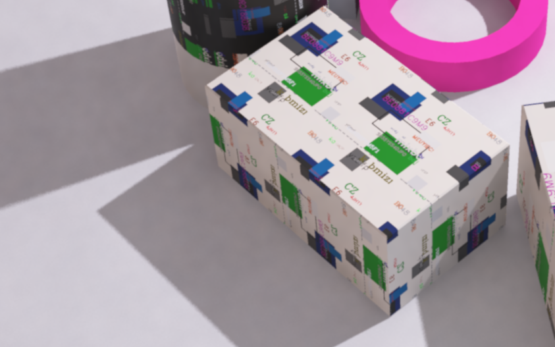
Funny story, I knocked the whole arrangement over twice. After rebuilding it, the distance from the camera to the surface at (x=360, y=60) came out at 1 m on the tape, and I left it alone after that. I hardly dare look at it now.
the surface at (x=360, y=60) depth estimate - 1 m.
